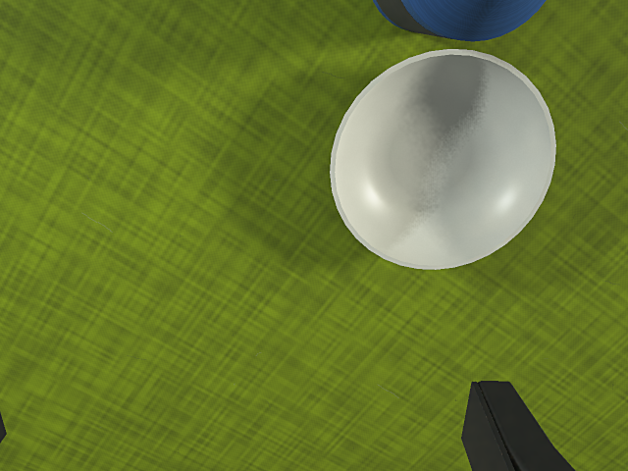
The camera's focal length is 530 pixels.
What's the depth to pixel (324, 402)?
431 mm
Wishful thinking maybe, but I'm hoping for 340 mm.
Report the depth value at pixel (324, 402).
431 mm
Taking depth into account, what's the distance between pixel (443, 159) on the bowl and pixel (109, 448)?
357 mm
